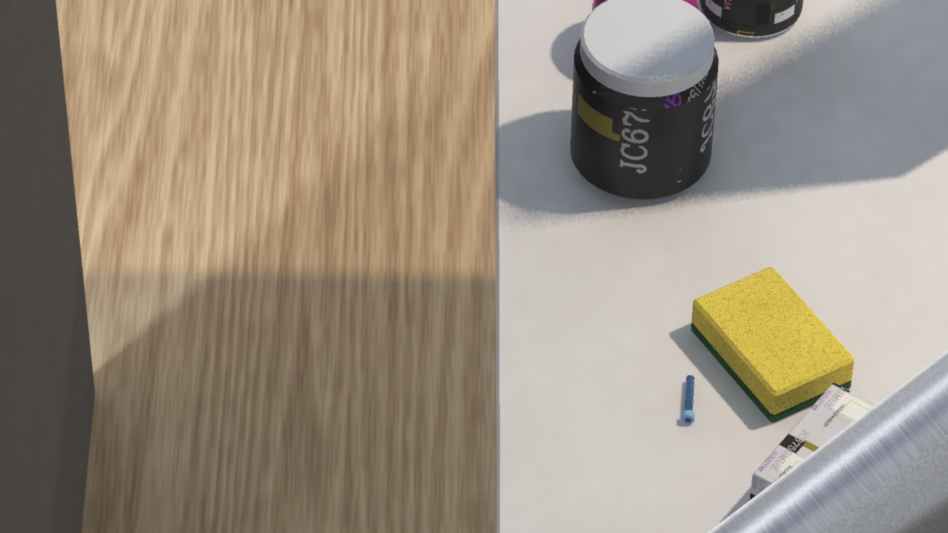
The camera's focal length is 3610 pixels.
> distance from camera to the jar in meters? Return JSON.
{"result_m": 2.14}
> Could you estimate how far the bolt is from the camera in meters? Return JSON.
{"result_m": 2.08}
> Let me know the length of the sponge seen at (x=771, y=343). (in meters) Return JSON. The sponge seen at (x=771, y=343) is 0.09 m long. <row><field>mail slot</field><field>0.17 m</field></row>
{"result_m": 0.09}
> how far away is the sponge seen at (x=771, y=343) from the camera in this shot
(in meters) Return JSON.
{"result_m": 2.08}
